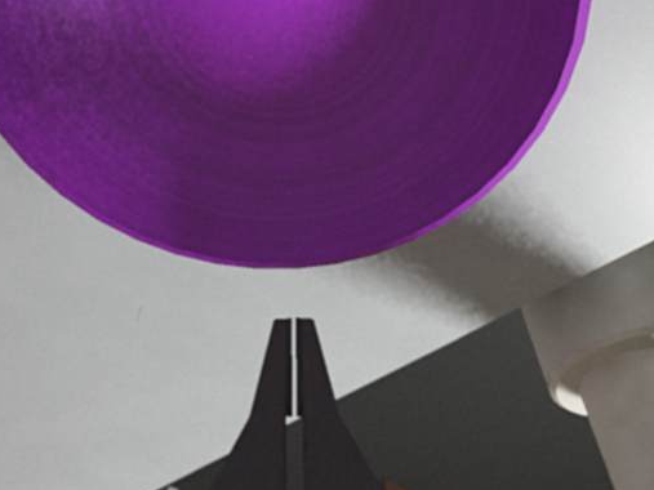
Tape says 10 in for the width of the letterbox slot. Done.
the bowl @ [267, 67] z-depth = 8.2 in.
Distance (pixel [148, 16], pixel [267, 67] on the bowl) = 1.7 in.
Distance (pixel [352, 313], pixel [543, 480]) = 90.3 in.
